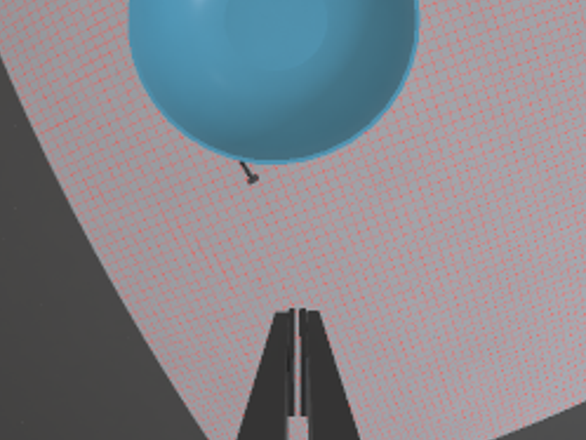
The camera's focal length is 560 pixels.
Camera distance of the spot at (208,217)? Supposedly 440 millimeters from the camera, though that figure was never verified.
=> I'd say 454 millimeters.
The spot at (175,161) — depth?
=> I'd say 437 millimeters.
